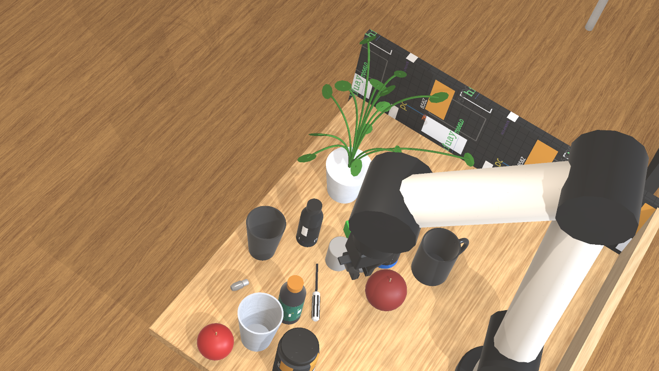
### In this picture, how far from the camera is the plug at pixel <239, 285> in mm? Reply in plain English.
I'd say 1814 mm.

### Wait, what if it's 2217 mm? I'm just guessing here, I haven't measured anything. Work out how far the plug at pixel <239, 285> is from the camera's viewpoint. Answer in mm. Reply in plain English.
Depth: 1814 mm.

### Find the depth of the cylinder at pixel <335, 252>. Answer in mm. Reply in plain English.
About 1835 mm.

